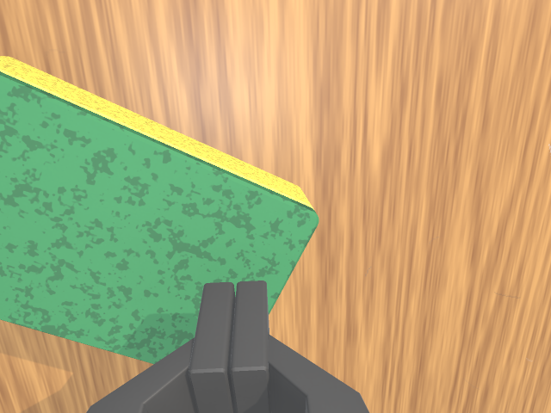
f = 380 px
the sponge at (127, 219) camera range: 114 millimetres
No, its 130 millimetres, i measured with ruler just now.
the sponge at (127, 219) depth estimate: 130 millimetres
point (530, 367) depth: 226 millimetres
